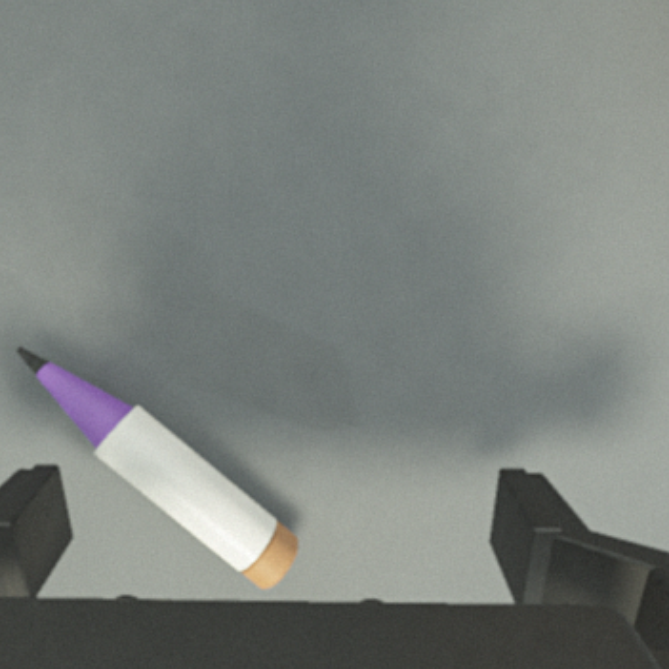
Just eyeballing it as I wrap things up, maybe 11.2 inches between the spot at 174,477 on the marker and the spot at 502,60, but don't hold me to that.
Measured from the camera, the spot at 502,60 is 5.1 inches away.
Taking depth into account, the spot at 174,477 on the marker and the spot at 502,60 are 5.2 inches apart.
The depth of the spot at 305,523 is 6 inches.
